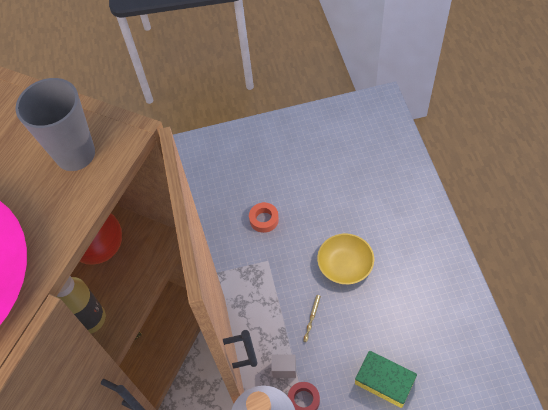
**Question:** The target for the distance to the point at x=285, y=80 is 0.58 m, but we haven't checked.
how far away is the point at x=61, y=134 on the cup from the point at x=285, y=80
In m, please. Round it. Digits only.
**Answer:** 1.9

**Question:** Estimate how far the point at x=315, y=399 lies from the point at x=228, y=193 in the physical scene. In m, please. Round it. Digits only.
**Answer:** 0.44

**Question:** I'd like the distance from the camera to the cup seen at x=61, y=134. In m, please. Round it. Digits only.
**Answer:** 0.69

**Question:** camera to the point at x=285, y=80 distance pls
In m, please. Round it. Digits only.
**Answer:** 2.53

